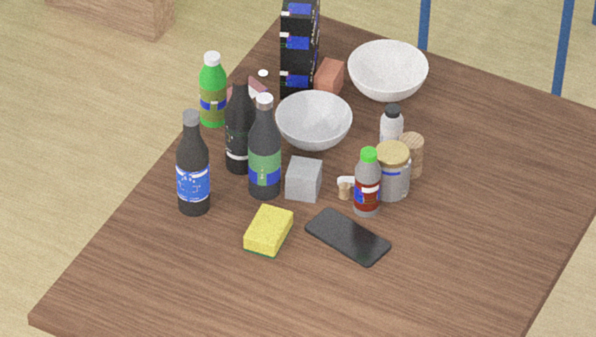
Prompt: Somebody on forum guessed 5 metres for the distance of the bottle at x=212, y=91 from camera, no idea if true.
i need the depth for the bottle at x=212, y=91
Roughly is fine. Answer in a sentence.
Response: It's 3.6 metres away.

